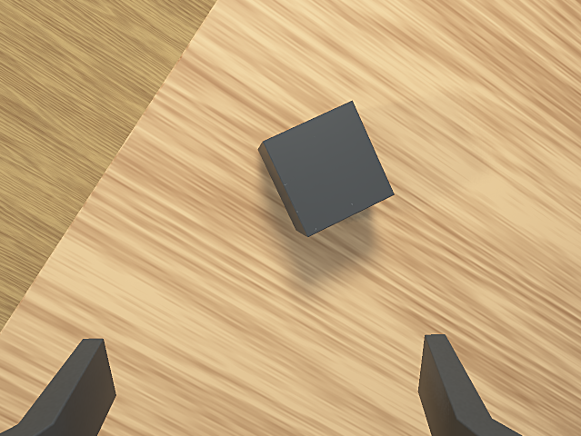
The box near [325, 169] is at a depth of 0.356 metres.
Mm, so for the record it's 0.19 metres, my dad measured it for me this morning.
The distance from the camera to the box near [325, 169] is 0.19 metres.
